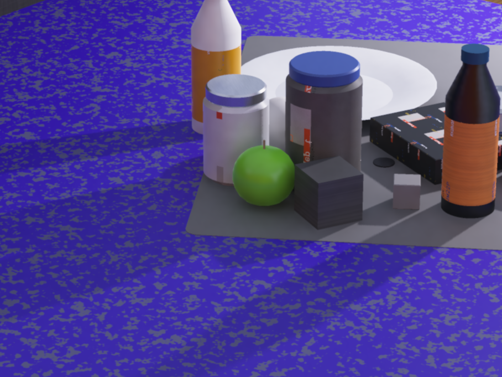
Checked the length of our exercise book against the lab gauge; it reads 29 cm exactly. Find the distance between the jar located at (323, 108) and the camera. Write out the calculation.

Real size ≈ 8.4 cm
Opposite edges: (285, 109), (361, 111)
Size in the image = √((361 - 285)² + (111 - 109)²) = 76 px
Focal length ≈ 1920 px
Distance from the camera = focal length · real size / size in the image = 1920 · 8.4 / 76 = 212.2 cm
